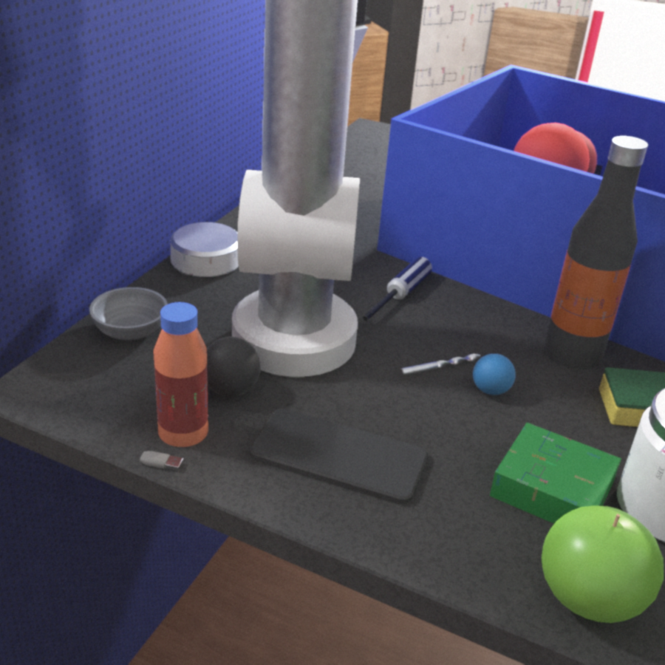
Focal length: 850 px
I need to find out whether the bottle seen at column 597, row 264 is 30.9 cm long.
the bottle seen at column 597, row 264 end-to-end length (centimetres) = 23.6
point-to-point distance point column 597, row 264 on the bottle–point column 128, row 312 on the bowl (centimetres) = 48
